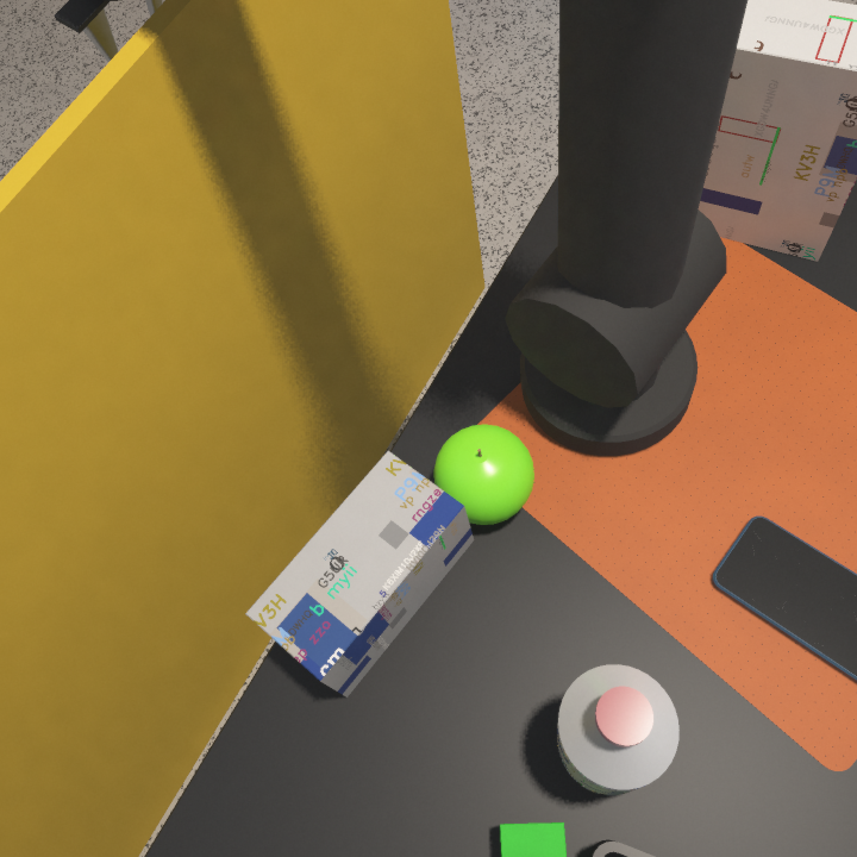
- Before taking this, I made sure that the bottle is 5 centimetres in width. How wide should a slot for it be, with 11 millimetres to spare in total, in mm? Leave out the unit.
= 61
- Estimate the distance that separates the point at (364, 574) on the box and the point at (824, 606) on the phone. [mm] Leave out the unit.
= 244
